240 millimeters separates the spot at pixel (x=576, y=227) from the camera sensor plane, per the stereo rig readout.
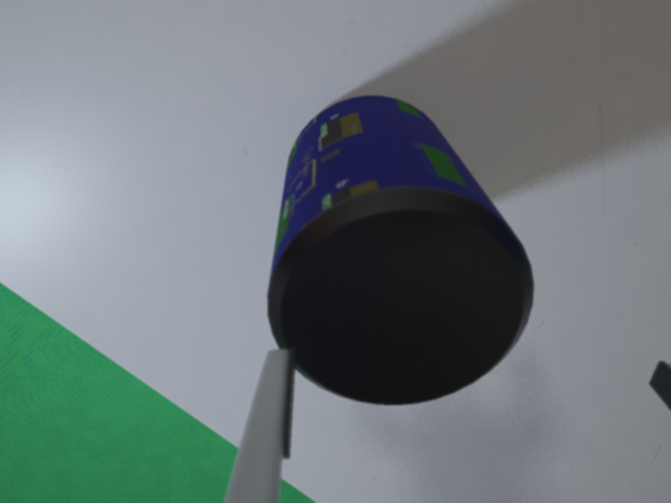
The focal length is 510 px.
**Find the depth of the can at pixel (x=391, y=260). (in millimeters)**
About 125 millimeters.

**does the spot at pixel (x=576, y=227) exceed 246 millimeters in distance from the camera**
No.

